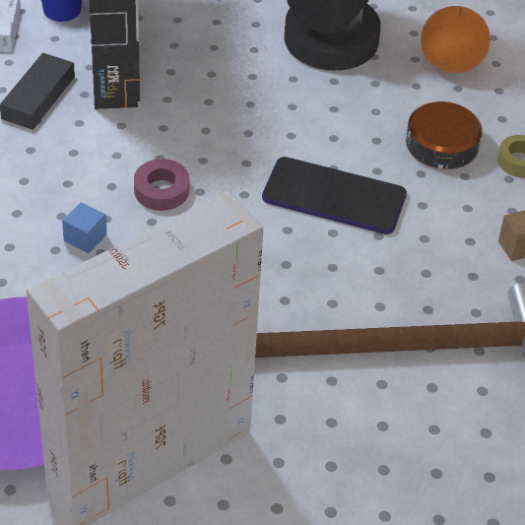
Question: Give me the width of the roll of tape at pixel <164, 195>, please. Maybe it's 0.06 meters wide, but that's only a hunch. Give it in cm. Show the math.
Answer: Distance from the camera ≈ 165.1 cm
Opposite edges: (134, 184), (188, 184)
Apparent span = 188 − 134 = 54 px
Focal length ≈ 1480 px
Real span = distance from the camera × apparent span ÷ focal length = 165.1 × 54 ÷ 1480 = 6.0 cm
